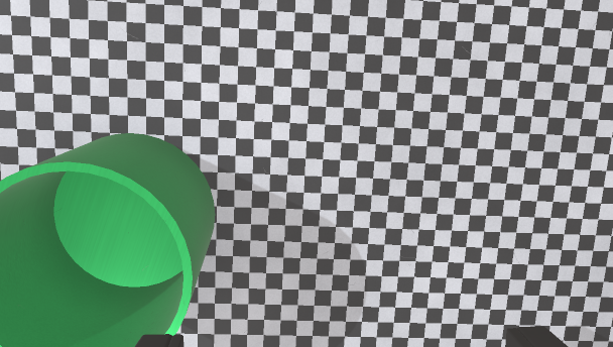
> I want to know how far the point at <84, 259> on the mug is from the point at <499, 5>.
around 23 centimeters
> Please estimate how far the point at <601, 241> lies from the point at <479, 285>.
around 6.7 centimeters
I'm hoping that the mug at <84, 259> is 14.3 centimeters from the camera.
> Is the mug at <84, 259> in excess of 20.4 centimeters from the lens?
yes
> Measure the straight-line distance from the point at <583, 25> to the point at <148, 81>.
around 20.6 centimeters
